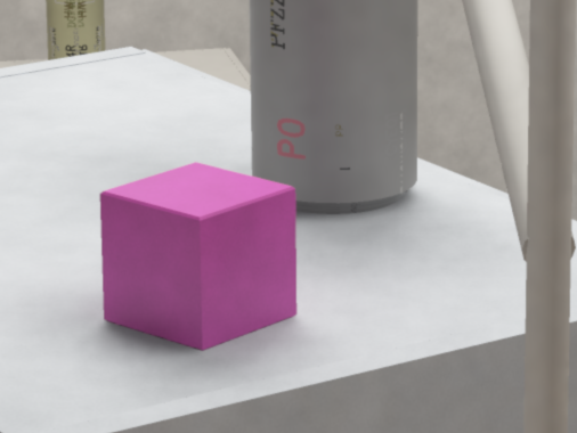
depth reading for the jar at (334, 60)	1074 millimetres.
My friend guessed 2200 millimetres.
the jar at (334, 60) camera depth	1074 millimetres.
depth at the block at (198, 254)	950 millimetres.
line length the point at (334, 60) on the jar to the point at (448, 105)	2782 millimetres.
